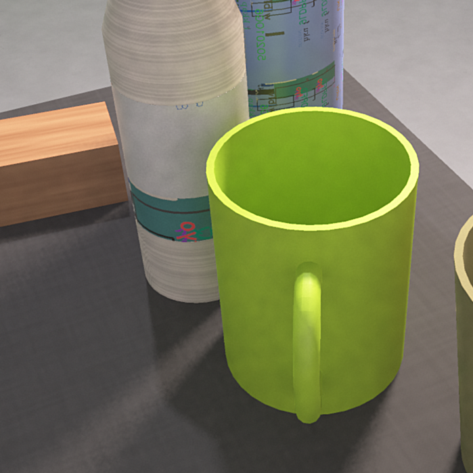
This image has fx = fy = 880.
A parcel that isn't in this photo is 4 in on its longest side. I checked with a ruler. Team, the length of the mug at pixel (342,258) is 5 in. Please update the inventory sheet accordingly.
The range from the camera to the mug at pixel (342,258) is 12 in.
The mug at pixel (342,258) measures 3 in across.
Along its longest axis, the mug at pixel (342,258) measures 5 in.
